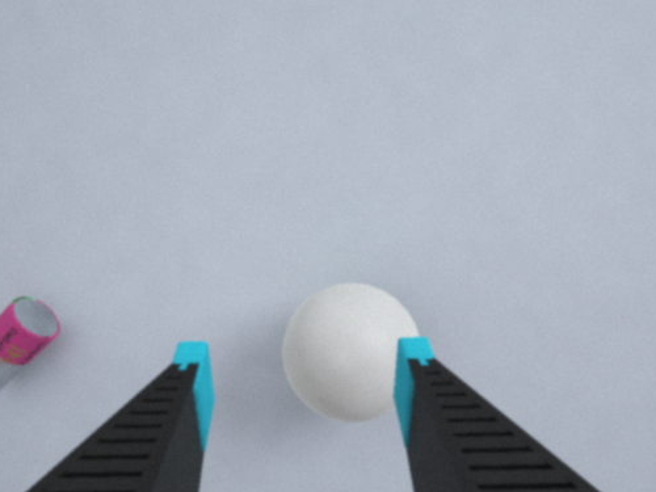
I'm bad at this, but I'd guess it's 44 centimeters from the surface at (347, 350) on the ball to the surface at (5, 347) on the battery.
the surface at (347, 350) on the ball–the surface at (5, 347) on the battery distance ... 21.5 centimeters
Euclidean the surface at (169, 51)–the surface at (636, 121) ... 24.9 centimeters
